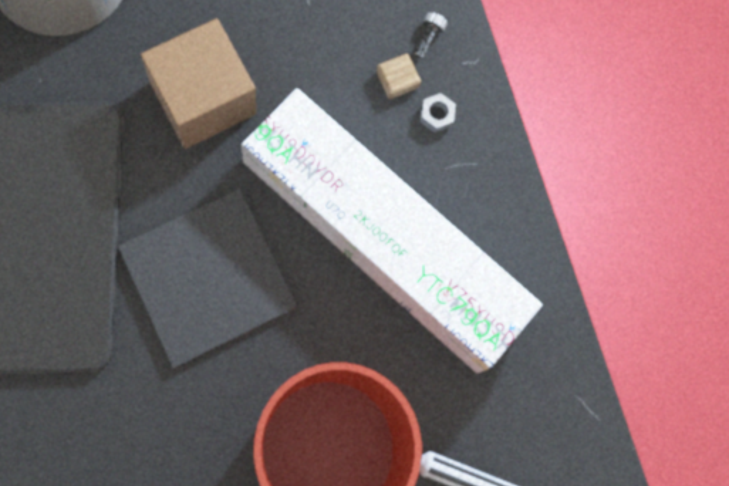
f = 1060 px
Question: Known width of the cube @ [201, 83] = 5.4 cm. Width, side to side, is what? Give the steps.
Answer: Real size: about 5.4 cm (given)
There's nothing to calculate: the width is 5.4 cm.
